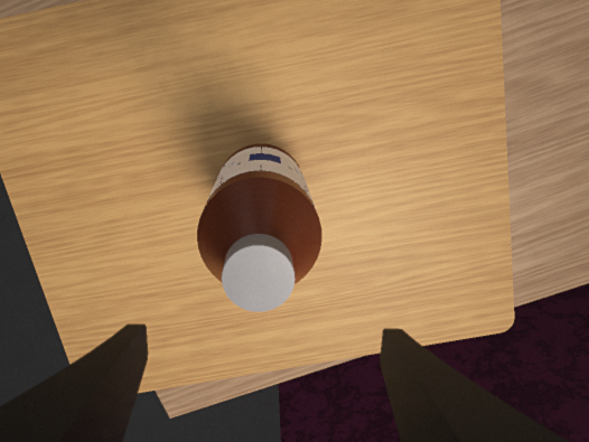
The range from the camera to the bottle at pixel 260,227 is 19.4 centimetres.
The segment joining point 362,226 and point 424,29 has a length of 14.6 centimetres.
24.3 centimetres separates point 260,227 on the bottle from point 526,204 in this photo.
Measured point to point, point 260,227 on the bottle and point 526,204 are 24.3 centimetres apart.
